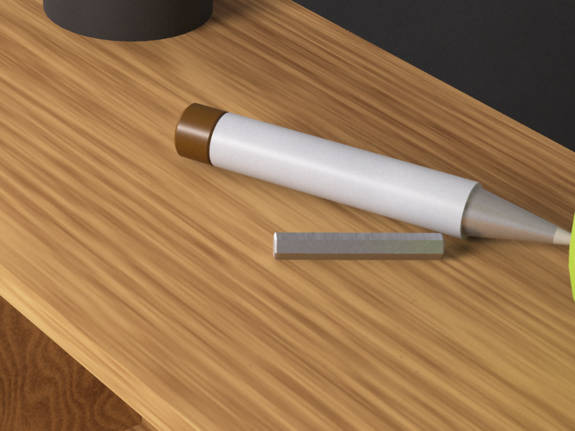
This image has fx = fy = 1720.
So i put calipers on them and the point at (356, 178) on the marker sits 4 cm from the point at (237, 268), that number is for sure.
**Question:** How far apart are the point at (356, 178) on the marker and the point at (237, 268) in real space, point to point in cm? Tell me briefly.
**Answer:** It comes to 4 cm.

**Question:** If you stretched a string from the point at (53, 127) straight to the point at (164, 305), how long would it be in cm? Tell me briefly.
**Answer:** 9 cm

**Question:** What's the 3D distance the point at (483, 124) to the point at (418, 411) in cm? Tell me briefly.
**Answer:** It comes to 13.5 cm.

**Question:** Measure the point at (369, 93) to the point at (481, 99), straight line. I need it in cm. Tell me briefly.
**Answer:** It comes to 48.6 cm.

